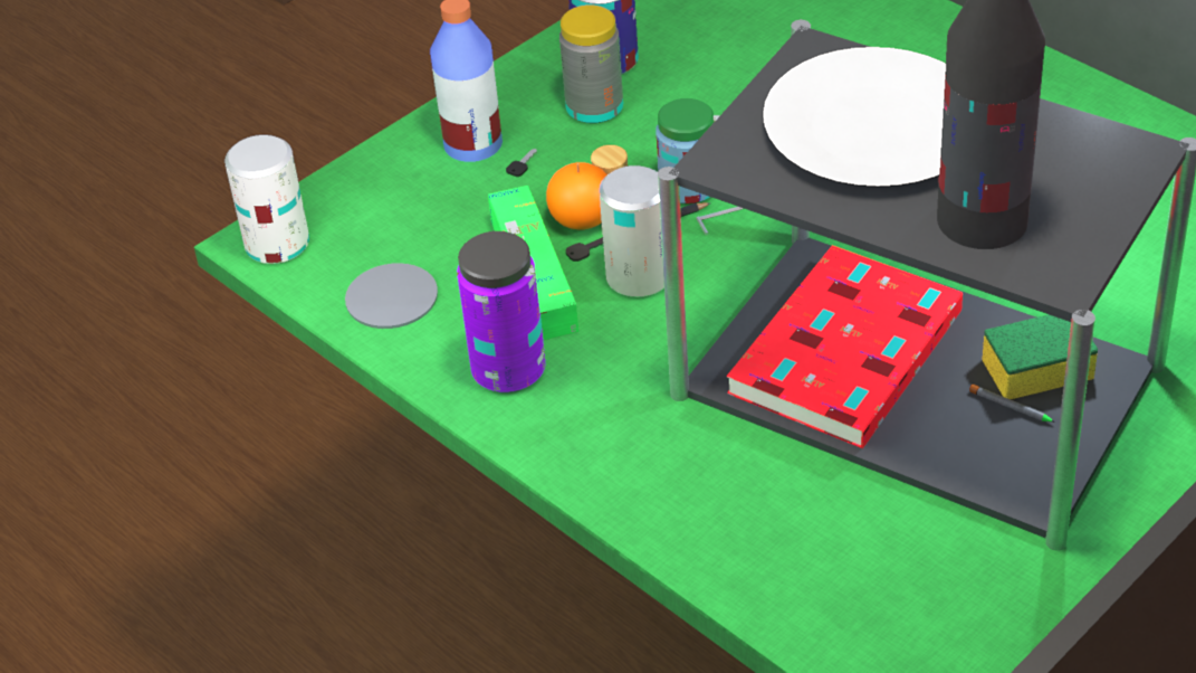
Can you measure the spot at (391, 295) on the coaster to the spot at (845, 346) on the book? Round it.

0.5 m

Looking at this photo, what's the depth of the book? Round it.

2 m

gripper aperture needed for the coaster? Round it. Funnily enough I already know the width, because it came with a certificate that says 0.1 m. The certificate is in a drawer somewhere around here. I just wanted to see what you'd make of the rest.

0.1 m

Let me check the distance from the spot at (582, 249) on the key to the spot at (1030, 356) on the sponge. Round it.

0.5 m

